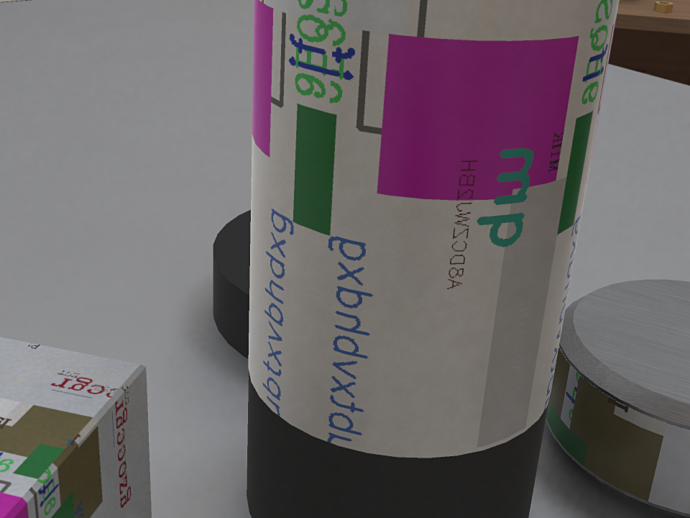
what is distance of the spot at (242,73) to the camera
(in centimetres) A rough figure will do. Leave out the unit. 65
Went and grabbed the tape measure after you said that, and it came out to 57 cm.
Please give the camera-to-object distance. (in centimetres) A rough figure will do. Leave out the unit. 57
